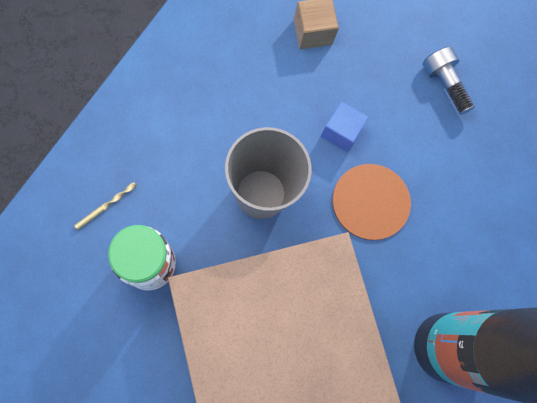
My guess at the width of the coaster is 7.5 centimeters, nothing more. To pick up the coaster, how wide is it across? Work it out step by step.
Distance ≈ 64.6 cm
Edge pixels: (332, 202), (410, 202)
Span in the image = 410 - 332 = 78 px
Focal length ≈ 550 px
Physical span = distance × span in the image / focal length = 64.6 × 78 / 550 = 9.2 cm
